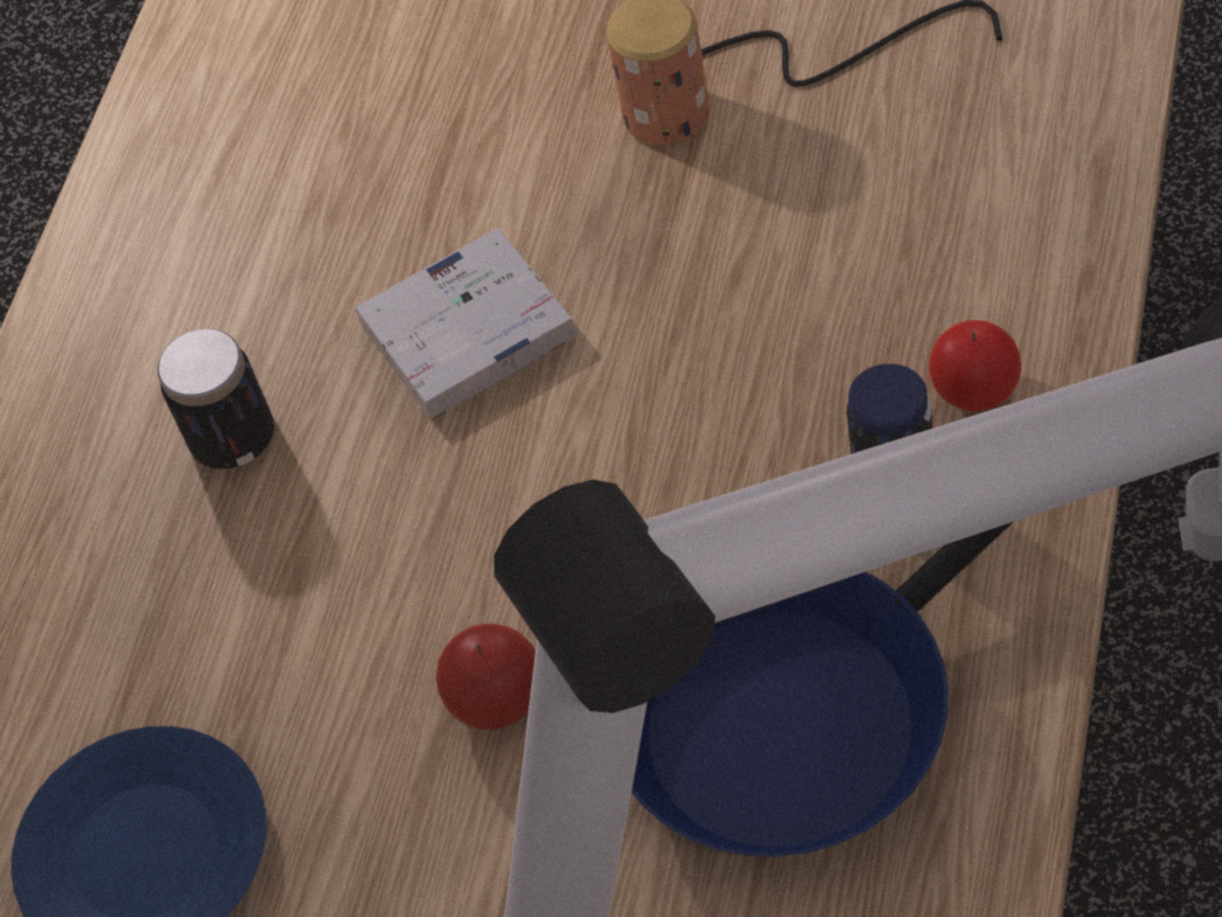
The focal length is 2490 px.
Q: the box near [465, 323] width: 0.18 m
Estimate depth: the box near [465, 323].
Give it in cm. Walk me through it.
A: True span = 18.0 cm (your figure)
Endpoints: (391, 365), (539, 279)
Apparent span = √((539 - 391)² + (365 - 279)²) = 171 px
Depth = focal length · true span / apparent span = 2490 · 18.0 / 171 = 262.1 cm
